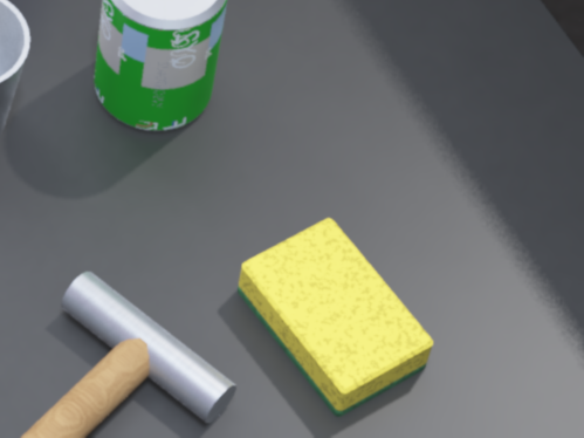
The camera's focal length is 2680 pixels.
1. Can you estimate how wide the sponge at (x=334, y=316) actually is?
The sponge at (x=334, y=316): about 0.07 metres.
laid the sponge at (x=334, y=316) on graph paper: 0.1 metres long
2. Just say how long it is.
Using the given value, 0.1 metres.
